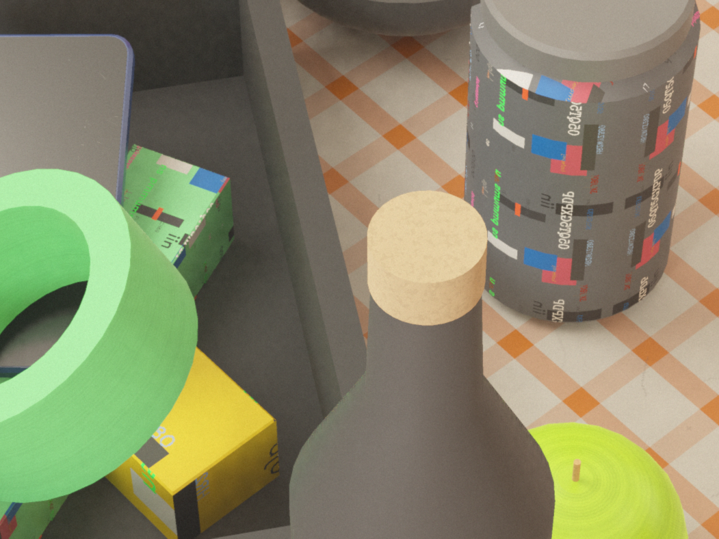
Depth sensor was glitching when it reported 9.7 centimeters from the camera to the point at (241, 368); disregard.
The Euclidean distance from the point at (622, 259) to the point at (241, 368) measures 15.3 centimeters.
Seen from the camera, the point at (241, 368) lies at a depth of 97 centimeters.
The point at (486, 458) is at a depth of 67.6 centimeters.
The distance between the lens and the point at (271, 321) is 98.4 centimeters.
